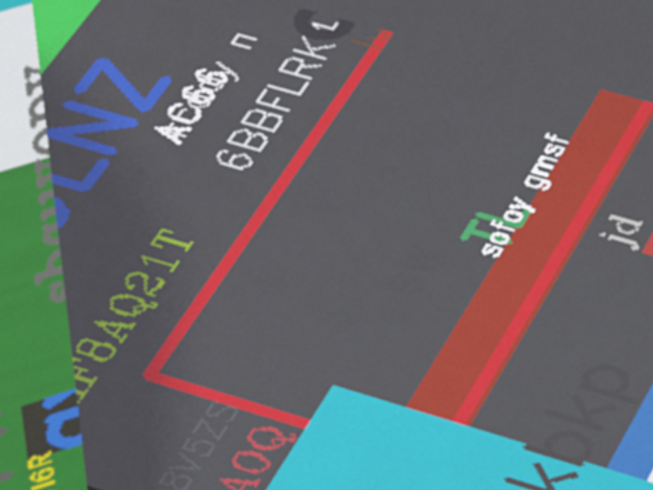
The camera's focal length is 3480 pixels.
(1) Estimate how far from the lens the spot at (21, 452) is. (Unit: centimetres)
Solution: 27.5
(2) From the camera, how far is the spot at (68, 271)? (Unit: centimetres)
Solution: 43.3
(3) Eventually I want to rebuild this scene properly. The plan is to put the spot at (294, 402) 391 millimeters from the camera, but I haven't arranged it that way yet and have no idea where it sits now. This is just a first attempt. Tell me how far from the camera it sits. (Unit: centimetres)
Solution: 41.5
